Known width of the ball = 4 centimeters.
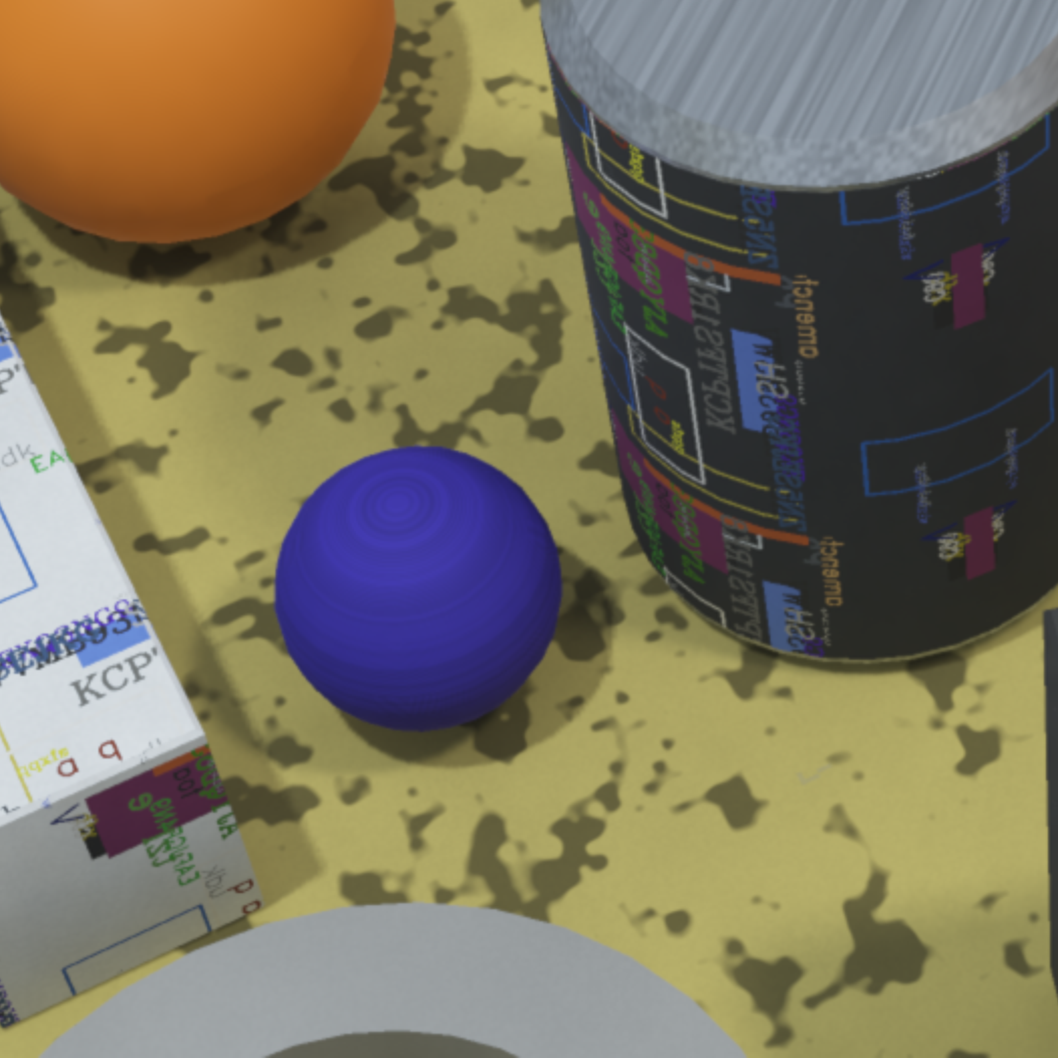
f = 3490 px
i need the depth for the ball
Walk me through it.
Physical size = 4.0 cm (given)
Endpoints: (291, 525), (544, 652)
Apparent size = sqrt((544 - 291)^2 + (652 - 525)^2) = 283 px
Depth = focal length * physical size / apparent size = 3490 * 4.0 / 283 = 49.3 cm
